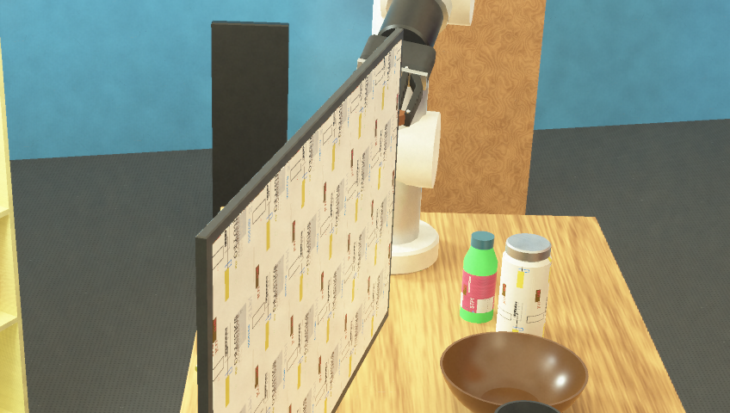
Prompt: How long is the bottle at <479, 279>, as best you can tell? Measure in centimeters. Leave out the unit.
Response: 12

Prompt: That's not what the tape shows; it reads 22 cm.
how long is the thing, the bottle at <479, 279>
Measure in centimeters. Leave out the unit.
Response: 22

